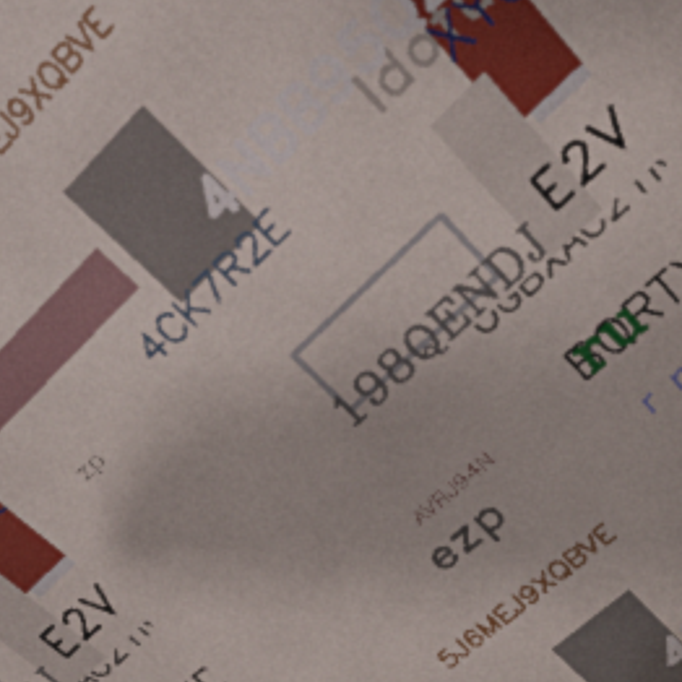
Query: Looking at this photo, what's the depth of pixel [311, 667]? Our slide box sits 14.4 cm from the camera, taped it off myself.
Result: 14.6 cm
